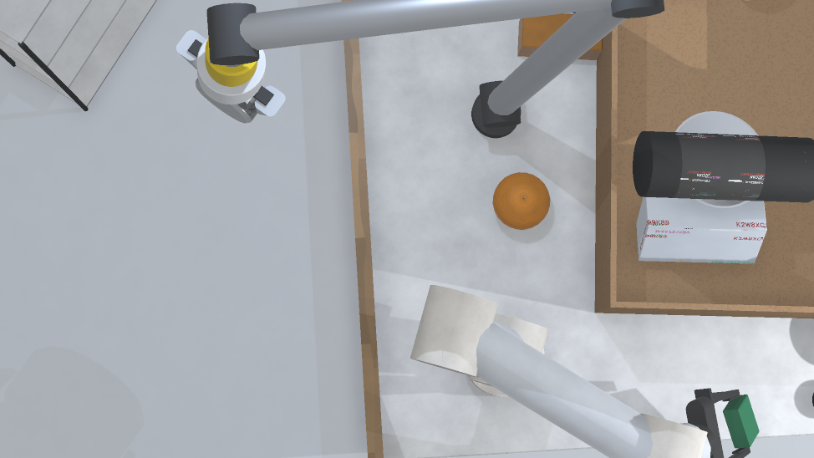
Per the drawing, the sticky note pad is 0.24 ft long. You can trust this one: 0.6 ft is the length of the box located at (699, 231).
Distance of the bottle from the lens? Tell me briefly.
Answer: 8.4 ft.
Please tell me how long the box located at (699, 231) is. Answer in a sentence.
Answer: The answer is 0.6 ft.
